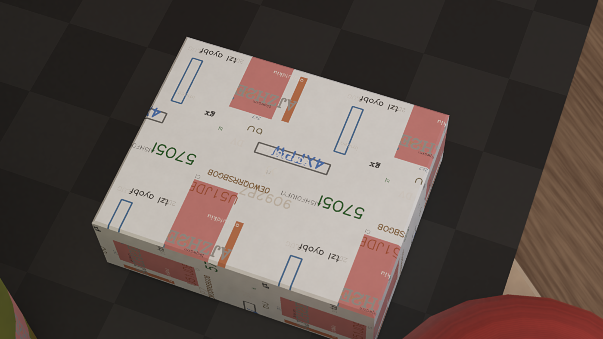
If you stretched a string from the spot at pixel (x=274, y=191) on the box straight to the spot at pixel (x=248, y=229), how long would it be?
roughly 1.4 centimetres

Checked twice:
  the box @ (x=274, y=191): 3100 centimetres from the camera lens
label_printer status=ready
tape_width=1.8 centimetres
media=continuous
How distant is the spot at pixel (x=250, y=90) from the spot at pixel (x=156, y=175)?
roughly 3.9 centimetres

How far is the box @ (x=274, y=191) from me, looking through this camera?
That 3100 centimetres doesn't fit this picture. I'd estimate 33.7 centimetres.

